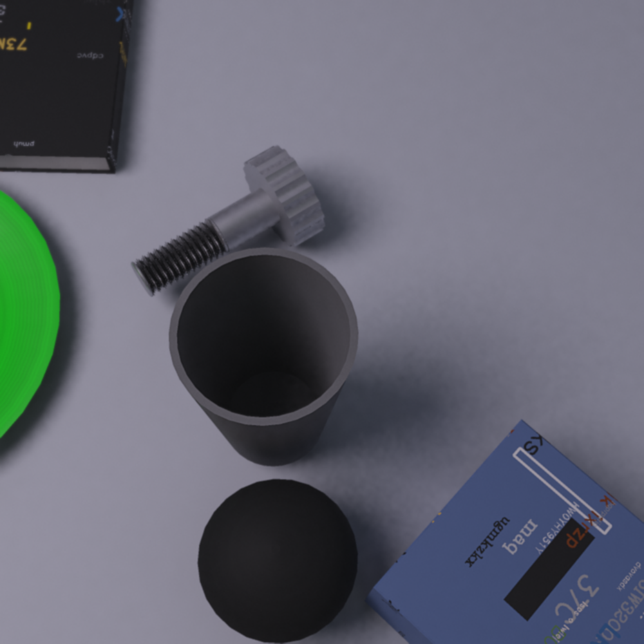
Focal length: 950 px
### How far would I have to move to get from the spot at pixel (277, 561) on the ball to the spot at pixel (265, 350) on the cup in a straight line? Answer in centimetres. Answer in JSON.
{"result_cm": 10.6}

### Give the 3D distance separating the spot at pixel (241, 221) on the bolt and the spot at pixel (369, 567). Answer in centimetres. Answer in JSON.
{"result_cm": 17.2}

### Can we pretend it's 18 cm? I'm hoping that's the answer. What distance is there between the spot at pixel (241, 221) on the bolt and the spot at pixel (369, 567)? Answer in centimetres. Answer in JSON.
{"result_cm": 17.2}

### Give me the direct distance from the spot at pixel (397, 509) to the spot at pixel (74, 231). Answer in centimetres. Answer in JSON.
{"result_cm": 21.5}

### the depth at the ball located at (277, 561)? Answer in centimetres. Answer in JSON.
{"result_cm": 36.5}

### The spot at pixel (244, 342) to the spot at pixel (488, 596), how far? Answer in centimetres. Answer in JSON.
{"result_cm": 14.9}

